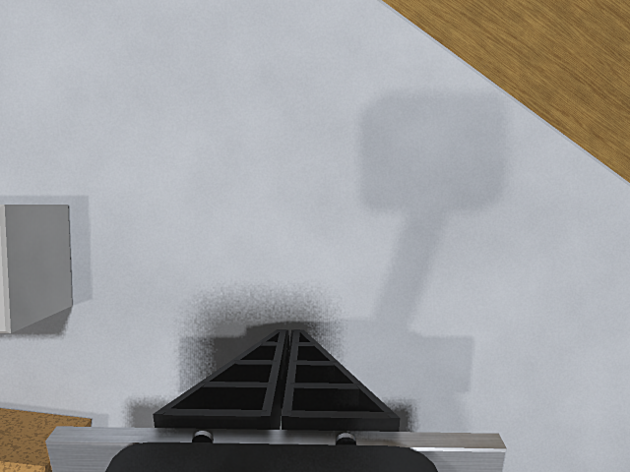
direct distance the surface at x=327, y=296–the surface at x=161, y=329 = 2.6 inches
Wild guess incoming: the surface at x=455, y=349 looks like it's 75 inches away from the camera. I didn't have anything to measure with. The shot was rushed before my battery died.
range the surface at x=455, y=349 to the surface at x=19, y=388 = 6.8 inches
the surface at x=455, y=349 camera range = 7.2 inches
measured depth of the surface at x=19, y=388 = 7 inches
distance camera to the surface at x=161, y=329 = 7 inches
